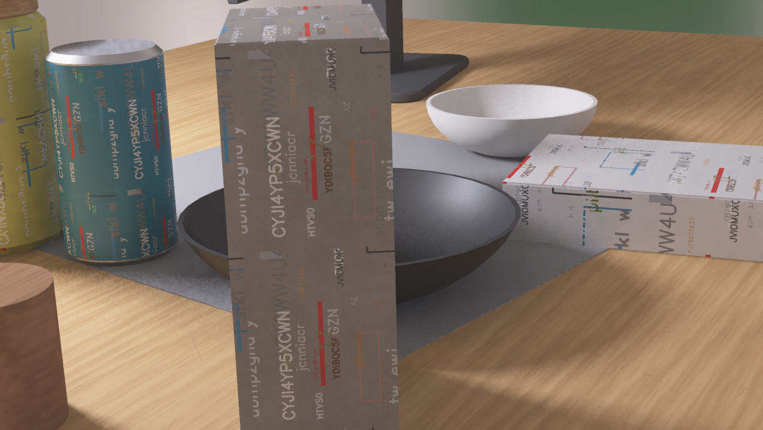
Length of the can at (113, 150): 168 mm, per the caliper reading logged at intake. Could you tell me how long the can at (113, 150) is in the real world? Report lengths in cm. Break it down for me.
Physical span ≈ 16.8 cm (from the question)
There's nothing to calculate: the length is 16.8 cm.
